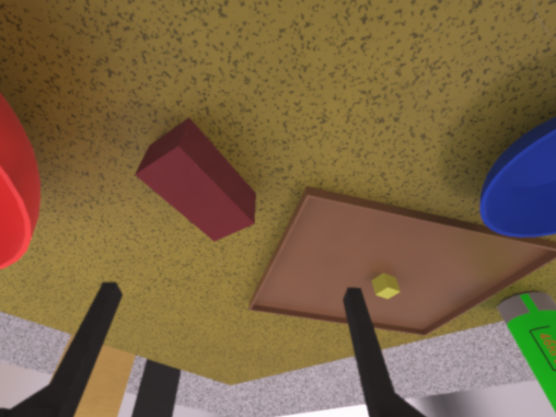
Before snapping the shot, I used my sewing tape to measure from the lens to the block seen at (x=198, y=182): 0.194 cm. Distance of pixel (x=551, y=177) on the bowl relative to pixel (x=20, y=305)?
0.595 m

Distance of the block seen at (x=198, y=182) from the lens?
About 0.194 m, going by the photo. Is 0.194 cm a typo?

